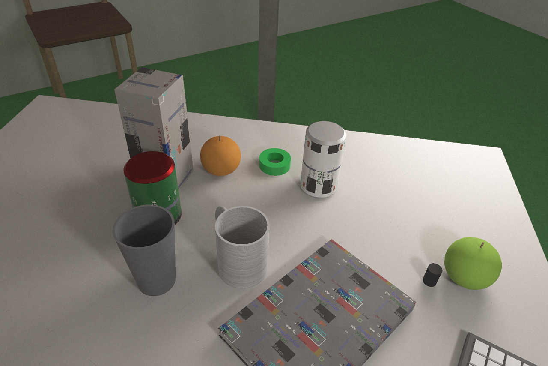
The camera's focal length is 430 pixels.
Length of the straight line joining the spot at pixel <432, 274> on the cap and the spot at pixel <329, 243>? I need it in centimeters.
15.3 centimetres
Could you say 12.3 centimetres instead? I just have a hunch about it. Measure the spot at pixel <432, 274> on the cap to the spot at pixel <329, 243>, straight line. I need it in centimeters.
15.3 centimetres
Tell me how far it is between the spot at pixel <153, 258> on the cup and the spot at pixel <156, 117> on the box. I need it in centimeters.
21.9 centimetres
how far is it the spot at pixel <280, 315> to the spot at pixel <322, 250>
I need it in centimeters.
12.8 centimetres
